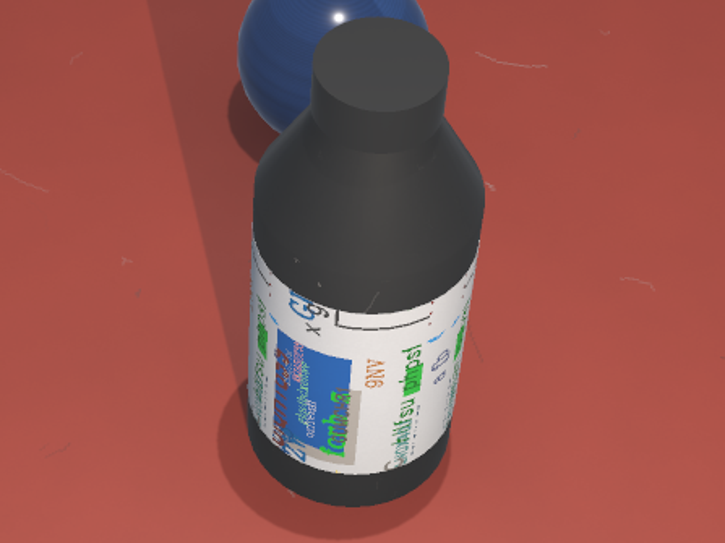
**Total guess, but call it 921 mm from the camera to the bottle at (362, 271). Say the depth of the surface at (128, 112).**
623 mm

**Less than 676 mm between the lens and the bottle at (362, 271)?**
Yes

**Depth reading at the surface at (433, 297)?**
478 mm

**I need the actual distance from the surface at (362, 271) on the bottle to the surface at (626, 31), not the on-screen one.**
225 mm

